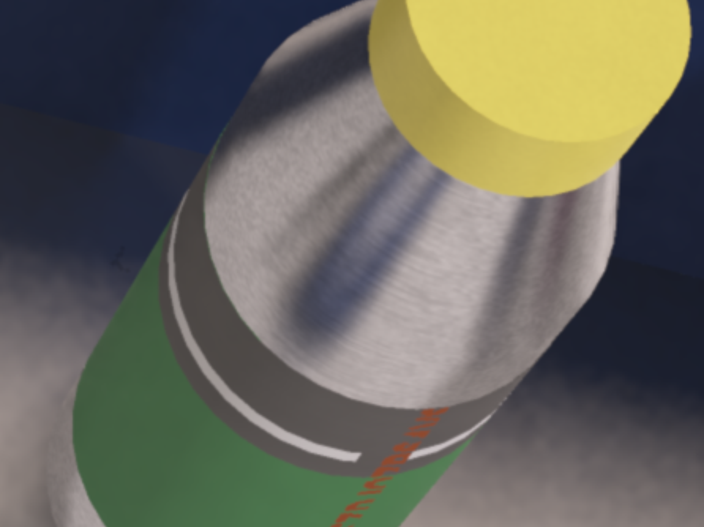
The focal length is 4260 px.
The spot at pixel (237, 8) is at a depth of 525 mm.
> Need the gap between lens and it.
525 mm
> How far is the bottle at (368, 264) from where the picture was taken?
443 mm
